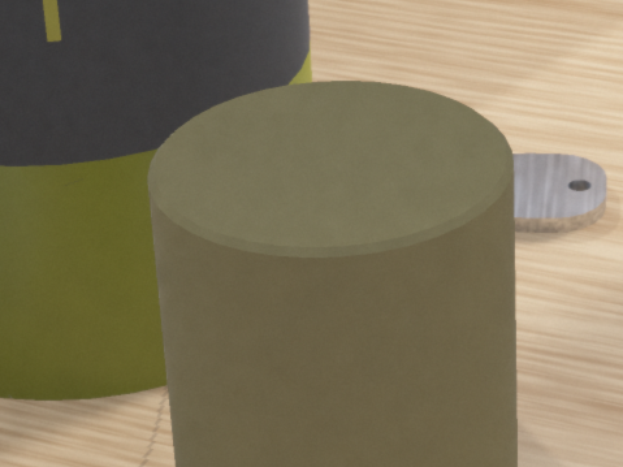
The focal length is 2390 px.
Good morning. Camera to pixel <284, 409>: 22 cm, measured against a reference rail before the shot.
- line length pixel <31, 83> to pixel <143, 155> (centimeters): 1.9
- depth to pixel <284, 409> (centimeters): 22
